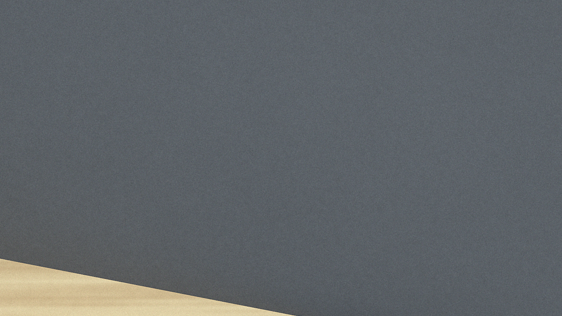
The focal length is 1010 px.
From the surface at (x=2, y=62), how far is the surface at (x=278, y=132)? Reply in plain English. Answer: About 8.6 centimeters, straight-line.
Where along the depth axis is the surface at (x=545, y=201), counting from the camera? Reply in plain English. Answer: 27.1 centimeters.
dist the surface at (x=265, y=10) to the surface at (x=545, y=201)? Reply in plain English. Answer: The distance is about 9.1 centimeters.
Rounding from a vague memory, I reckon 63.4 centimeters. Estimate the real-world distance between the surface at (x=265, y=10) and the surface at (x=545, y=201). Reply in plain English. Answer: approx 9.1 centimeters
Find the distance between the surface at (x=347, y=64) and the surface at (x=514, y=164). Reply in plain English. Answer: 5.2 centimeters
